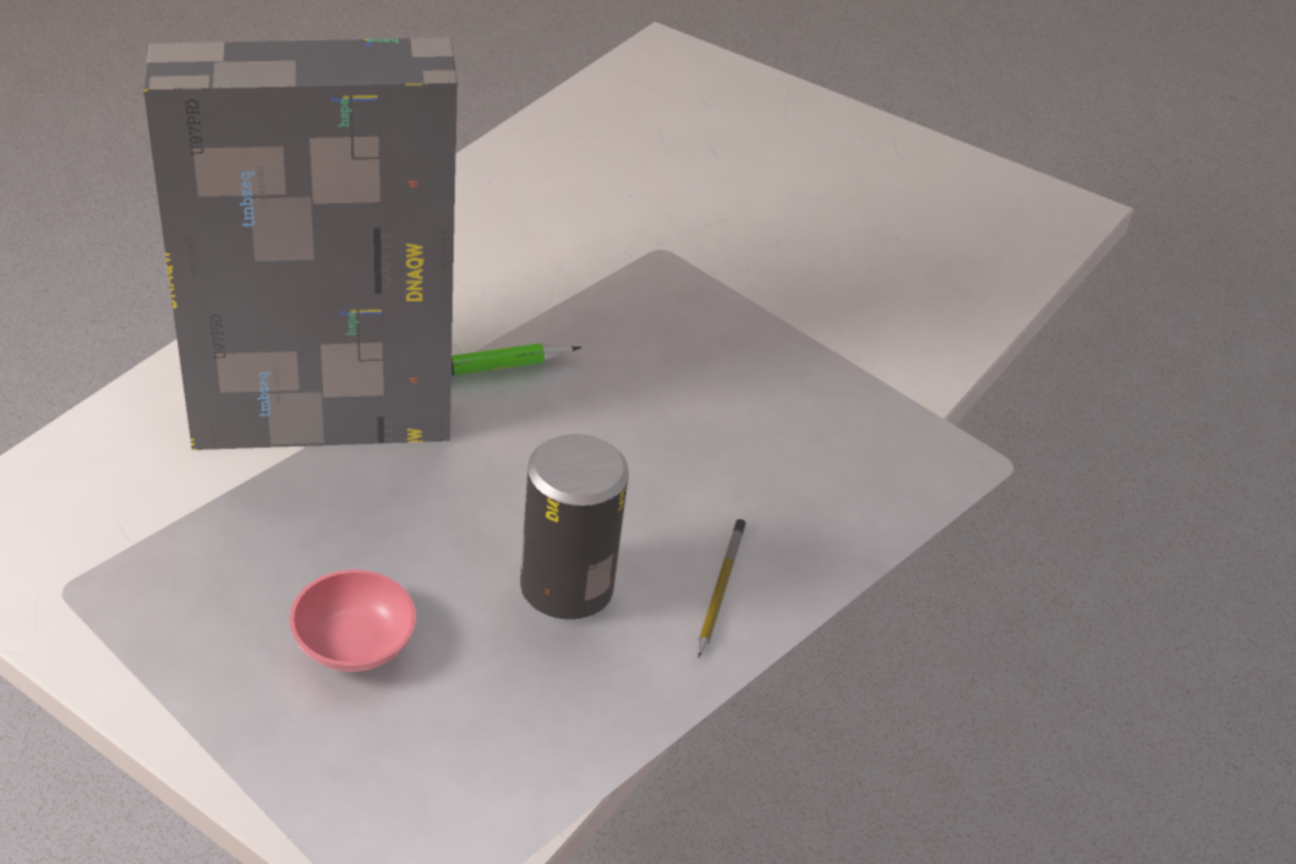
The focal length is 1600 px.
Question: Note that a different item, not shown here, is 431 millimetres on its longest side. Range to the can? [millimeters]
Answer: Depth: 1034 millimetres.

